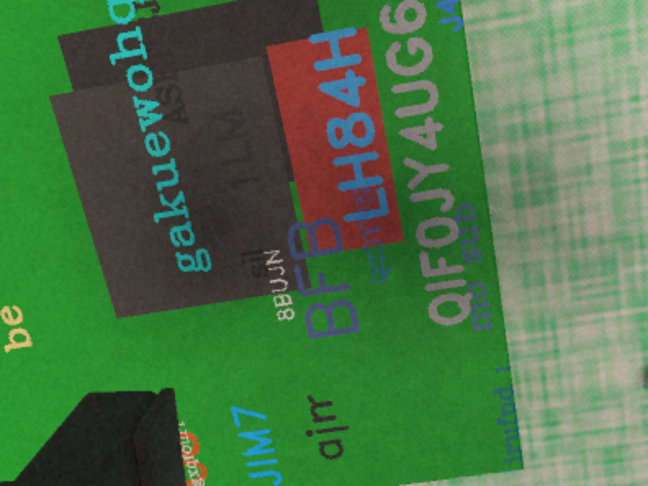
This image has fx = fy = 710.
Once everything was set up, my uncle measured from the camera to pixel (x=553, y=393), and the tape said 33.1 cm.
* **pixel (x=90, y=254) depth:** 29.8 cm
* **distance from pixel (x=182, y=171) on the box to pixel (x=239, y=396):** 9.9 cm
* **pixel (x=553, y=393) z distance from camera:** 33.1 cm
